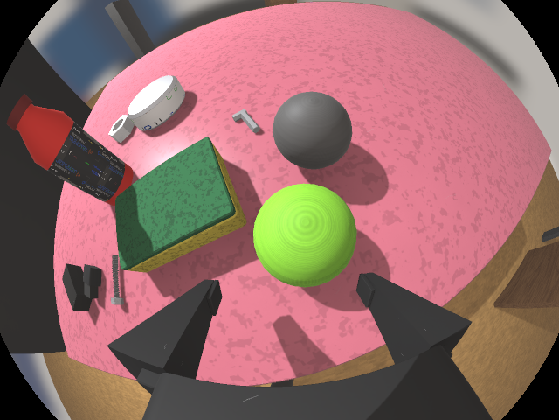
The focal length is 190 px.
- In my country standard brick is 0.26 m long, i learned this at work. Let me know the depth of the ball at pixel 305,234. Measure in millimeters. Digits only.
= 76
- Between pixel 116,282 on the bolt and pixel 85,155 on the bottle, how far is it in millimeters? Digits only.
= 126
